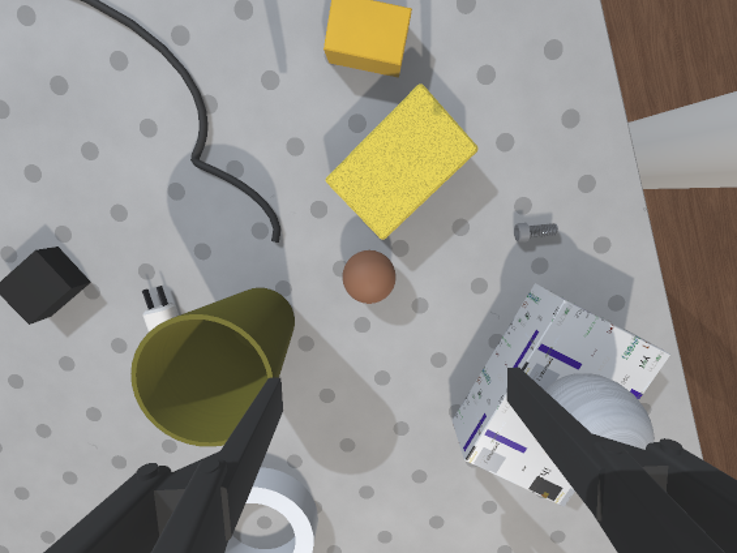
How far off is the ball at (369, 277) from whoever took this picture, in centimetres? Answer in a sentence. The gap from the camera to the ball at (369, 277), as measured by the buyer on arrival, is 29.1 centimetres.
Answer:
The answer is 29.1 centimetres.
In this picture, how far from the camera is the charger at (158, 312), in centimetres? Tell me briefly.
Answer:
Depth: 32.8 centimetres.
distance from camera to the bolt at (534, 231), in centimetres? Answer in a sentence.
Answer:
The camera is 31.1 centimetres from the bolt at (534, 231).
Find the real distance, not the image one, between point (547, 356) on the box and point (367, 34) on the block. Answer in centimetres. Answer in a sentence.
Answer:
It comes to 27.9 centimetres.
